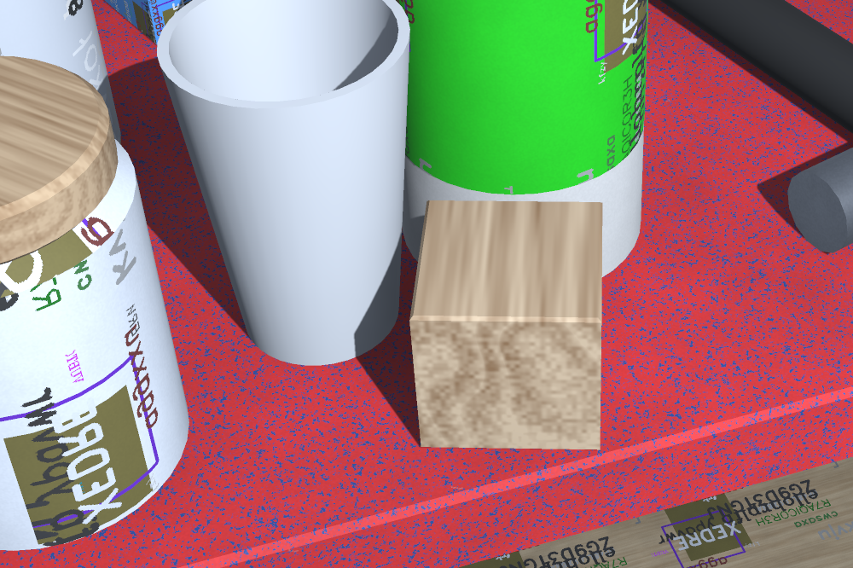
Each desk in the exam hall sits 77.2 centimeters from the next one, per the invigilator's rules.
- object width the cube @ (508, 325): 4.8 centimeters
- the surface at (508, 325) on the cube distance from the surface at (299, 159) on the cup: 6.7 centimeters
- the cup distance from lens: 40.4 centimeters
